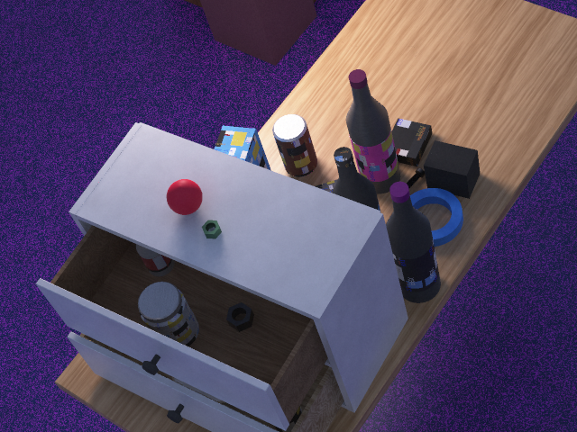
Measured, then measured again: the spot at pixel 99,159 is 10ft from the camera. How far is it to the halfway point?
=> 5ft
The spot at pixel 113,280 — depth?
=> ~6ft
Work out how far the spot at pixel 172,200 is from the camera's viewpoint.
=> ~5.5ft
